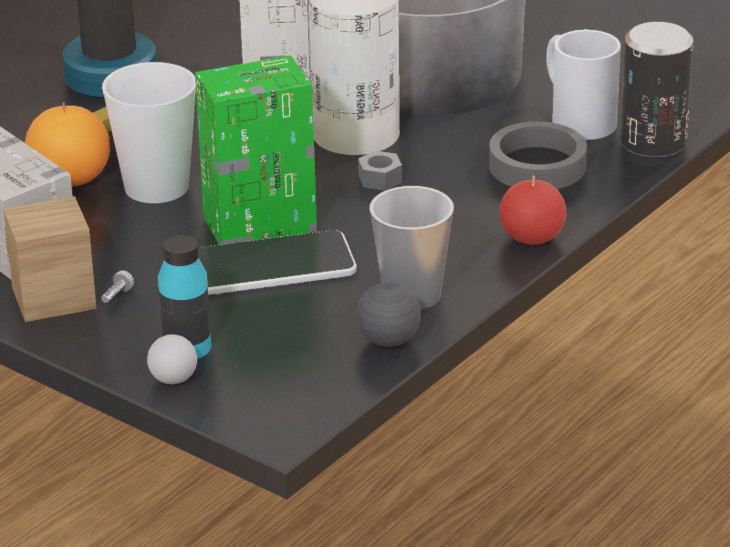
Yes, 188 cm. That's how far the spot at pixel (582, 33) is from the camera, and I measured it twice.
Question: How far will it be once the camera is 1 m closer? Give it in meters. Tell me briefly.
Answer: That would be 0.88 m.

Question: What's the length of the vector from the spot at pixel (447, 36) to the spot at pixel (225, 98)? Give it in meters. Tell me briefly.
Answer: It comes to 0.25 m.

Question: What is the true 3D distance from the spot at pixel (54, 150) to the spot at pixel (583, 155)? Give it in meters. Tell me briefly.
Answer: 0.39 m

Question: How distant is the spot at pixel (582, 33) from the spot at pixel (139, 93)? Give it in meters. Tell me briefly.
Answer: Straight line: 0.34 m.

